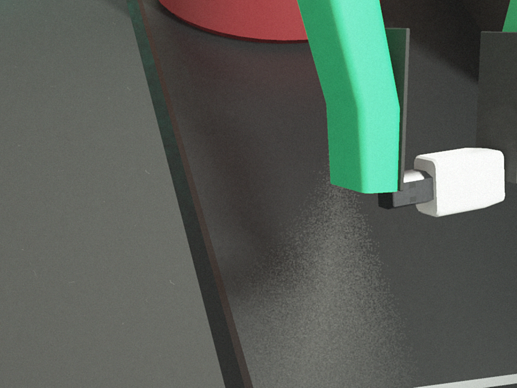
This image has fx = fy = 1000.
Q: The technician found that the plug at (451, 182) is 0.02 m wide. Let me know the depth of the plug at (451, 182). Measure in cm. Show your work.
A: Real span ~ 2.0 cm (from the question)
Edge pixels: (436, 152), (446, 215)
Span in the image = sqrt((446 - 436)**2 + (215 - 152)**2) = 64 px
Depth = focal length * real span / span in the image = 1000 * 2.0 / 64 = 31.2 cm
